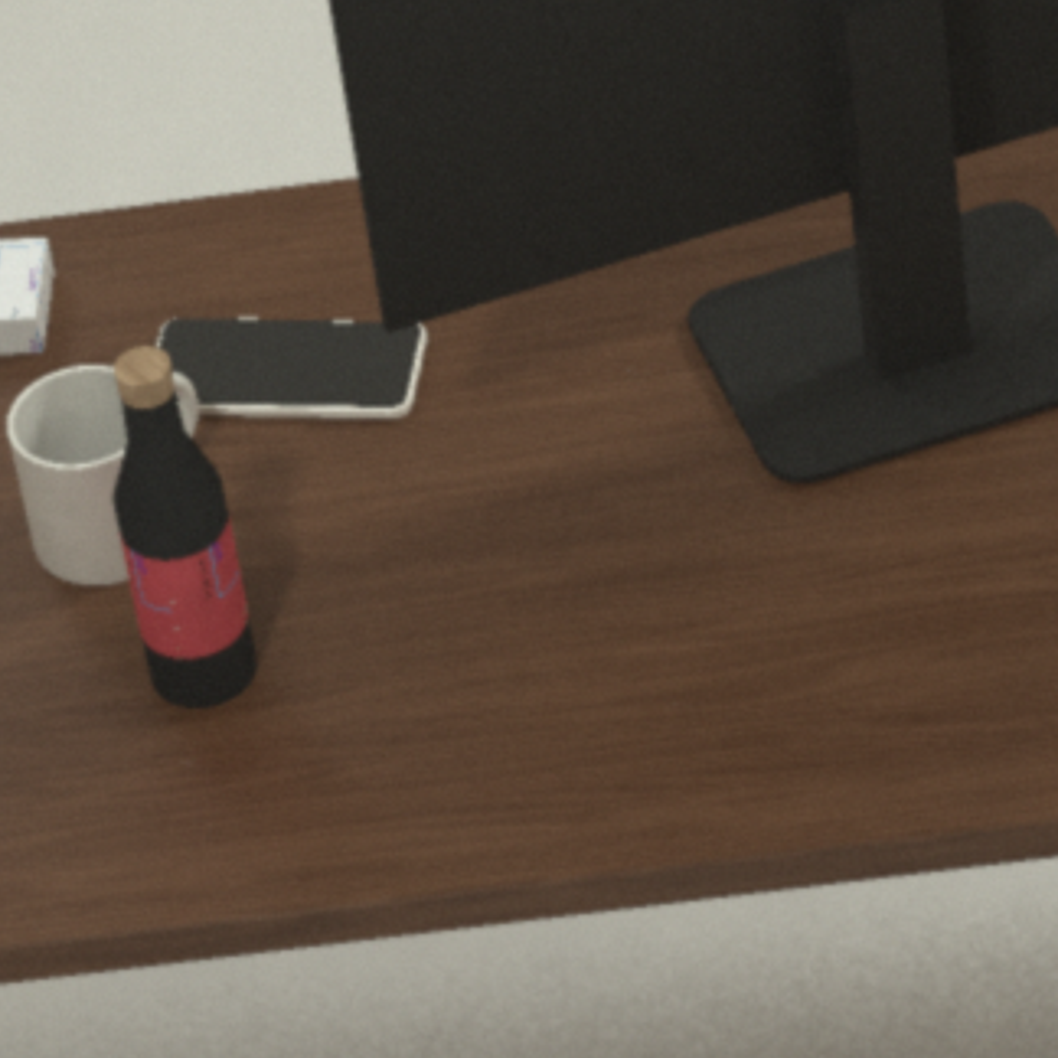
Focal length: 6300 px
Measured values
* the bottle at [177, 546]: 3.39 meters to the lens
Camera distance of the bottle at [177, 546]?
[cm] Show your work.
Distance ≈ 339.0 cm (as stated)
There's nothing to calculate: the depth is 339.0 cm.
